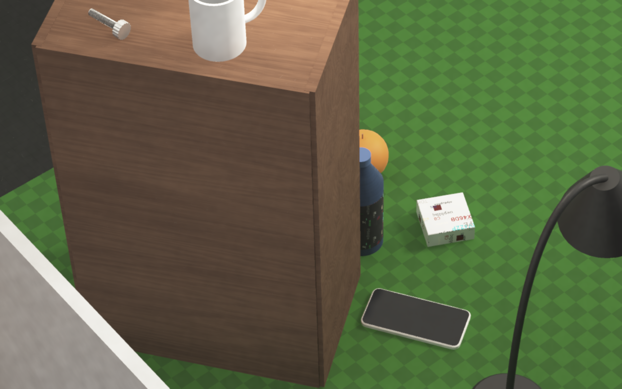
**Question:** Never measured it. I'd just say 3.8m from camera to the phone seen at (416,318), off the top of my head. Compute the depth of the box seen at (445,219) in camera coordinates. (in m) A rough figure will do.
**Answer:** ~2.9m

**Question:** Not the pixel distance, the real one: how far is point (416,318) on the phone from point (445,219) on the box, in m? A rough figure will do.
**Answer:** ~0.2m

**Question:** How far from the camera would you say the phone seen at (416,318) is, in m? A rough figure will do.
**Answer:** ~2.8m

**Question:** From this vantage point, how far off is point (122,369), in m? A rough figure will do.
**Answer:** ~2.3m

